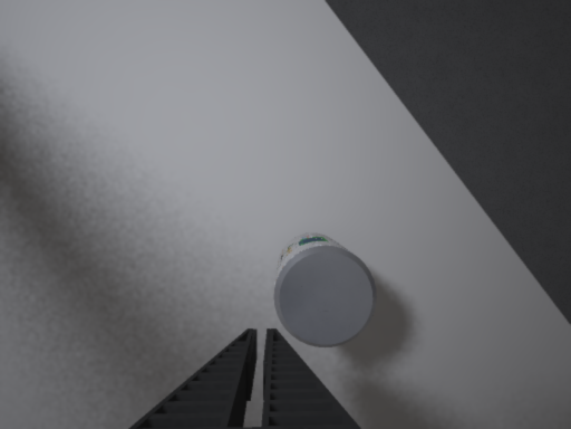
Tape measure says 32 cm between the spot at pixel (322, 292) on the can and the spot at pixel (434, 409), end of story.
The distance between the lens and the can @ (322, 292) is 27.1 cm.
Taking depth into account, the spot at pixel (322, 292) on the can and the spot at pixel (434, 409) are 32 cm apart.
